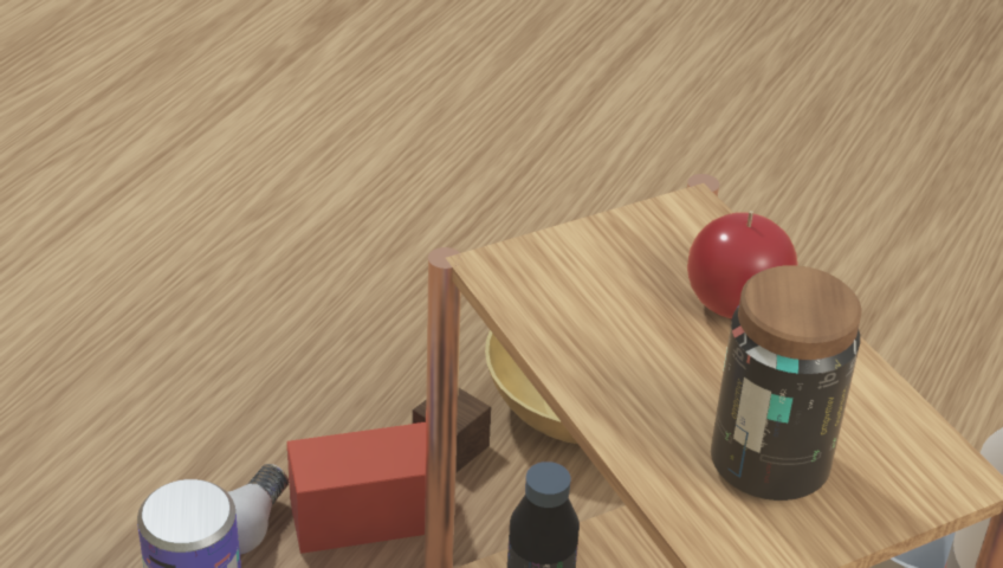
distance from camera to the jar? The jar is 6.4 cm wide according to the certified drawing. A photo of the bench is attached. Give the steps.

Physical span = 6.4 cm (from the question)
Edge pixels: (723, 368), (847, 397)
Span in the image = √((847 - 723)² + (397 - 368)²) = 127 px
Focal length ≈ 1670 px
Distance from the camera = focal length · physical span / span in the image = 1670 · 6.4 / 127 = 84.2 cm
